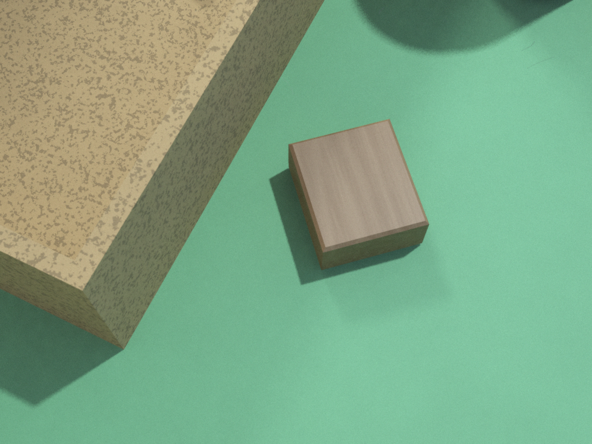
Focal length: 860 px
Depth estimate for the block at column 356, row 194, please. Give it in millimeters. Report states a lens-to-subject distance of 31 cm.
310 mm
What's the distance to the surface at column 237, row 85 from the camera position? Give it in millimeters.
Roughly 304 mm
